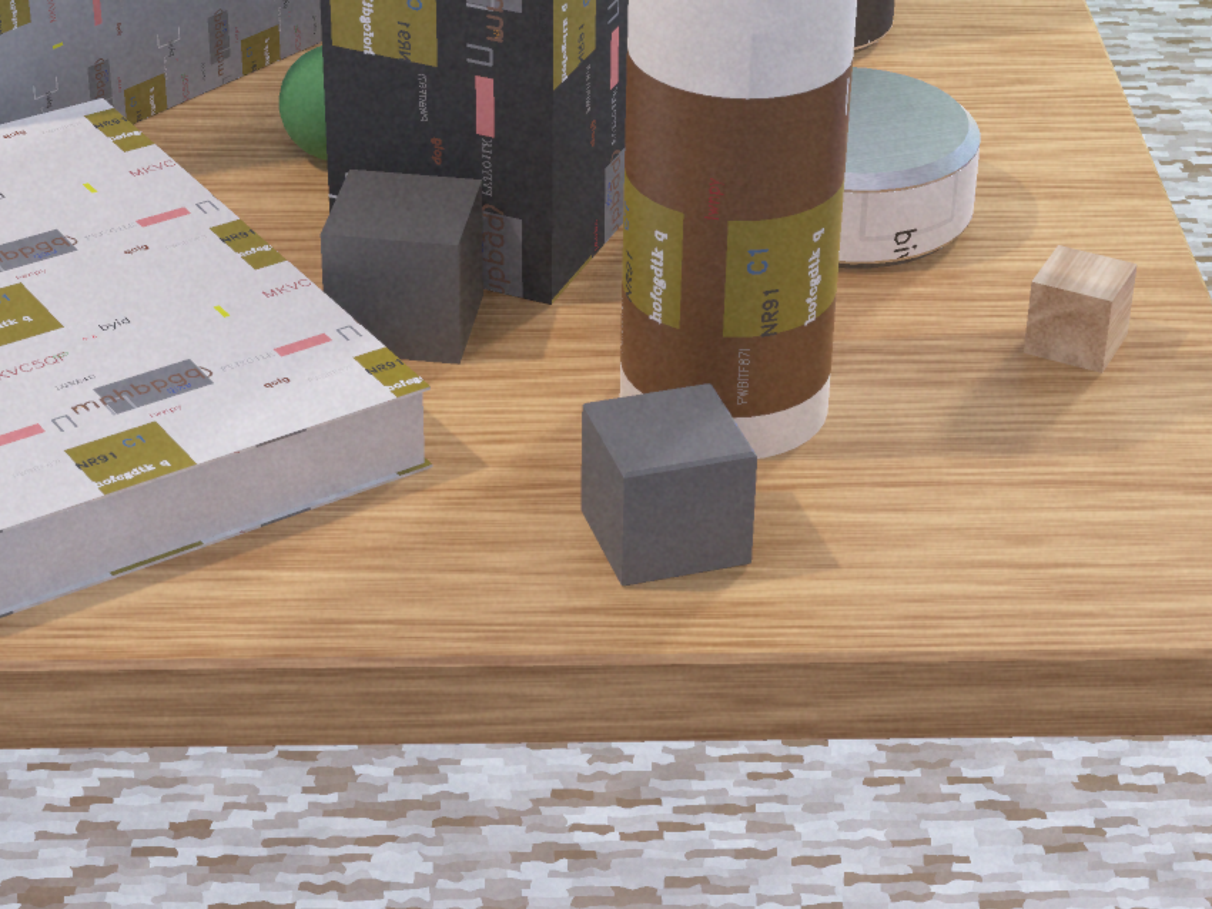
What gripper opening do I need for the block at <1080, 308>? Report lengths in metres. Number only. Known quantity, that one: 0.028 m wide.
0.028

